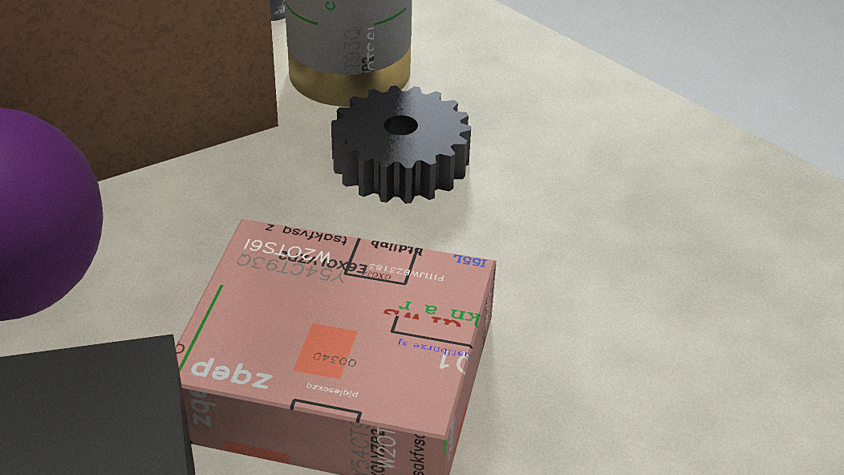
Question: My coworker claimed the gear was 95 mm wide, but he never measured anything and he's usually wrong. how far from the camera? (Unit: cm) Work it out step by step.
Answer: Actual span ≈ 4.9 cm
Opposite edges: (332, 144), (469, 144)
Apparent span = 469 - 332 = 137 px
Focal length ≈ 1250 px
Distance = focal length × actual span / apparent span = 1250 × 4.9 / 137 = 44.7 cm
